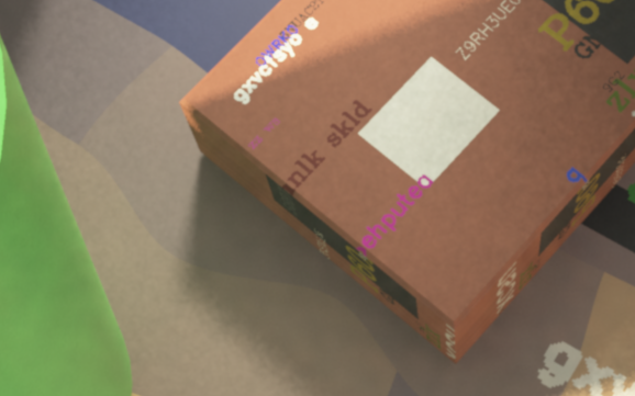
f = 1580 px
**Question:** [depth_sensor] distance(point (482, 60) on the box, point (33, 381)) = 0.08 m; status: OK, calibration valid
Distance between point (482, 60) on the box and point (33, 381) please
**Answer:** 0.08 m.

